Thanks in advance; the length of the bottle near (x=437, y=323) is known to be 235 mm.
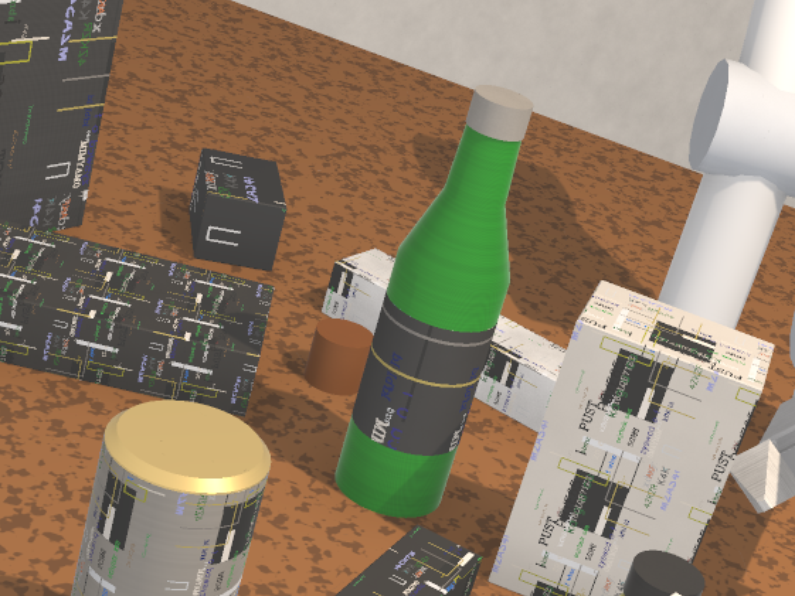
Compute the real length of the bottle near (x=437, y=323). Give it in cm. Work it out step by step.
Real span ≈ 23.5 cm (given)
No estimate is needed, so the answer is 23.5 cm.
